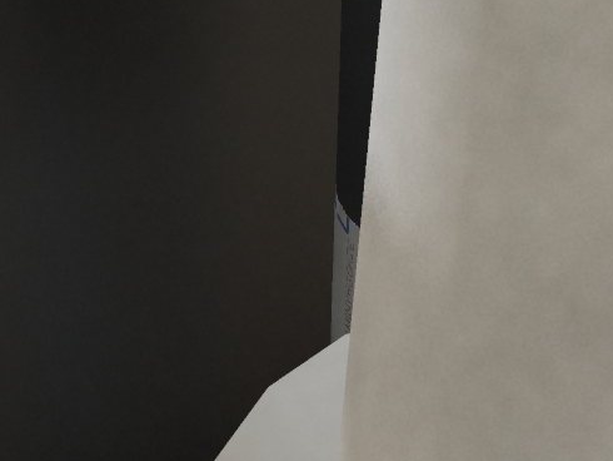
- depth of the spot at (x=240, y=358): 109 cm
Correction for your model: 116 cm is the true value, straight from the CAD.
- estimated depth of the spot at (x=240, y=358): 116 cm
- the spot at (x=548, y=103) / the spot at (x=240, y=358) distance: 40 cm
